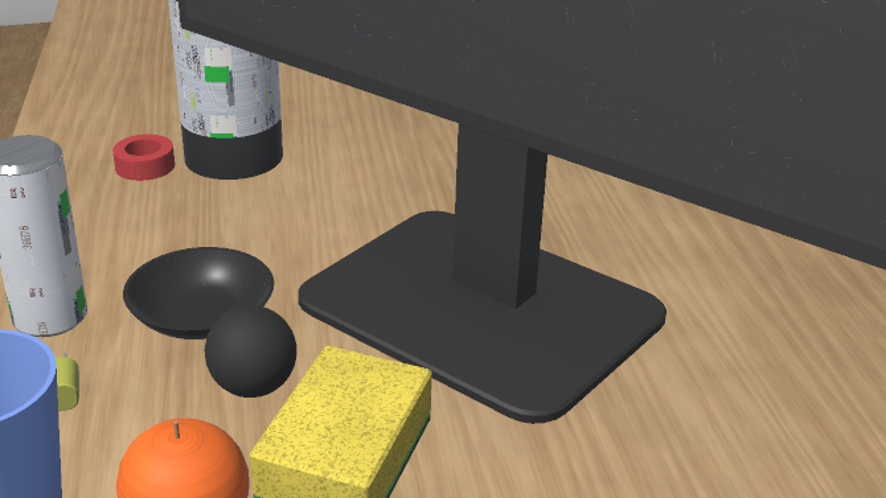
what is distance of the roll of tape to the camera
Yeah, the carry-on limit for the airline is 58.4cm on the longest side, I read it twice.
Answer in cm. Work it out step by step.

Physical span: about 5.1 cm
Edge pixels: (114, 157), (173, 157)
Span in the image = 173 - 114 = 59 px
Focal length: about 1150 px
Depth = focal length * physical span / span in the image = 1150 * 5.1 / 59 = 99.4 cm
